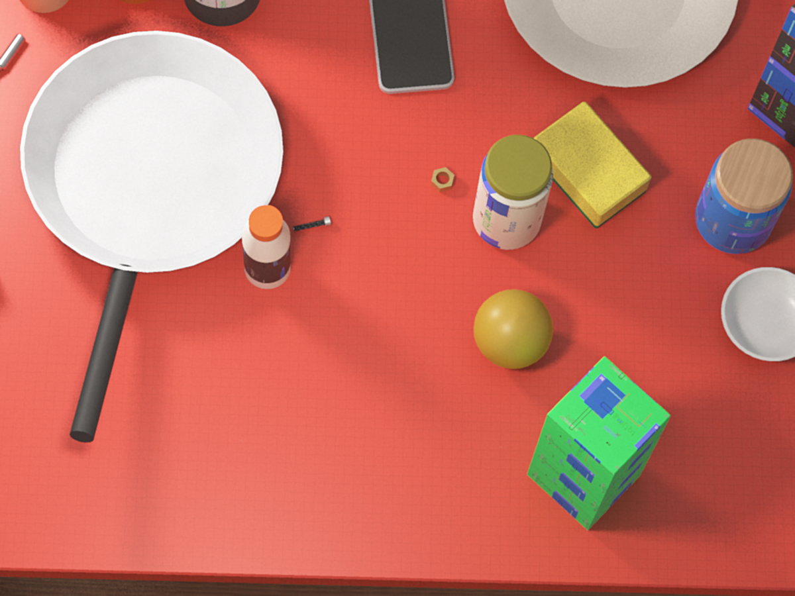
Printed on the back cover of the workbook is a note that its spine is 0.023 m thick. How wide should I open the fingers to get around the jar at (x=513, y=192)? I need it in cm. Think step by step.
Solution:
Depth: about 208.6 cm
Edge pixels: (479, 183), (546, 200)
Span in the image = sqrt((546 - 479)^2 + (200 - 183)^2) = 69 px
Focal length: about 2350 px
Physical span = depth * span in the image / focal length = 208.6 * 69 / 2350 = 6.1 cm
